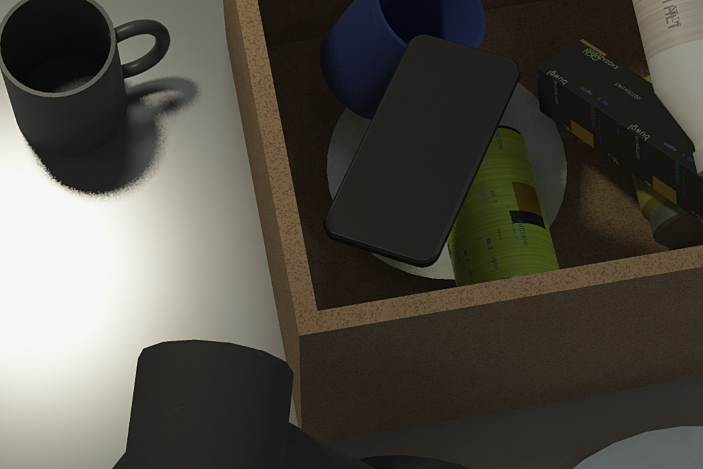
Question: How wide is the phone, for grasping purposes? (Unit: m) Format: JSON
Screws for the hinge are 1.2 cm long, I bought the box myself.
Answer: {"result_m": 0.07}

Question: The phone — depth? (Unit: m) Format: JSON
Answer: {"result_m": 1.33}

